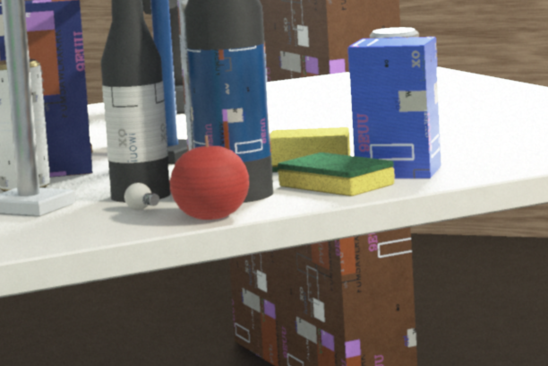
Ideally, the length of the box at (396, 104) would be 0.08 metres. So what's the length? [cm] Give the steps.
Depth ≈ 165.9 cm
Endpoints: (391, 38), (398, 178)
Size in the image = √((398 − 391)² + (178 − 38)²) = 140 px
Focal length ≈ 1650 px
Real size = depth × size in the image / focal length = 165.9 × 140 / 1650 = 14.1 cm
